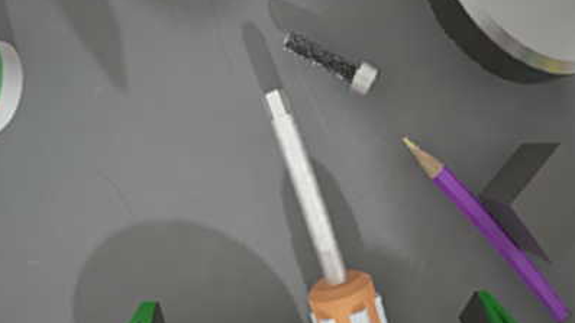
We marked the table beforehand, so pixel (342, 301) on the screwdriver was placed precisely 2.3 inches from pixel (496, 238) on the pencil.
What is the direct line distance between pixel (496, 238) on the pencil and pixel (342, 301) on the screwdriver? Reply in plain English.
I get 2.3 inches.
